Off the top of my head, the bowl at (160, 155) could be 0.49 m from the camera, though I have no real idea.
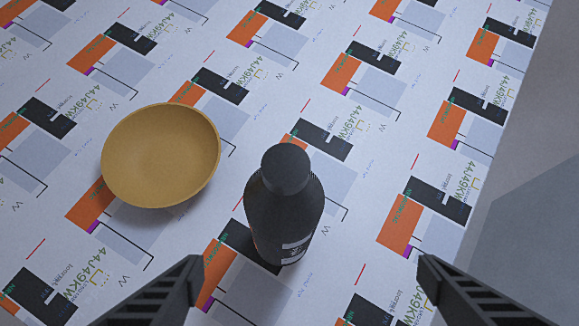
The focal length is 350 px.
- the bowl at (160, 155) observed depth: 0.419 m
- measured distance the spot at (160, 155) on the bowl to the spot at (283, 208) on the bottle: 0.248 m
